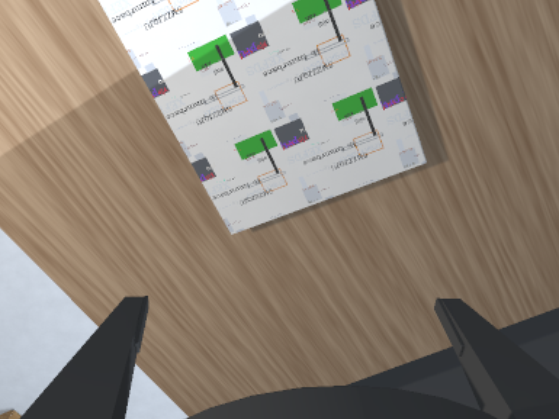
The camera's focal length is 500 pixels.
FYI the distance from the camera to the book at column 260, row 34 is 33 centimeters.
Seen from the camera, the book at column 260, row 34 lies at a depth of 33 centimeters.
